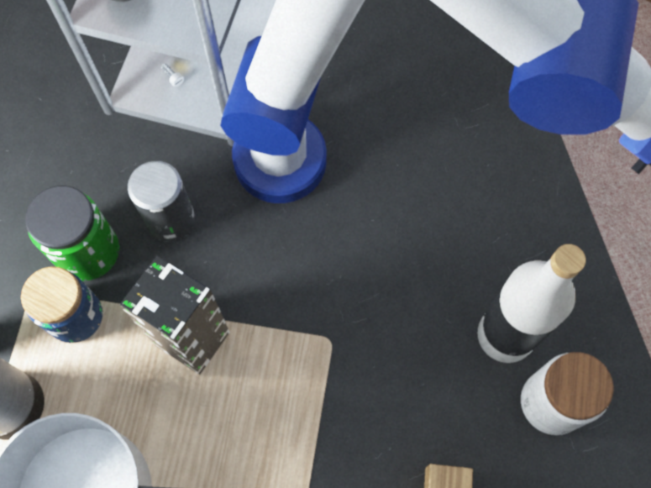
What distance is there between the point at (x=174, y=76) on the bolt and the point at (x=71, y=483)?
Approximately 22.3 in.
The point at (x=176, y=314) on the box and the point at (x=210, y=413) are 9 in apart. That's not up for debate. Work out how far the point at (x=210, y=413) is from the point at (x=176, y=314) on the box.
9 in.
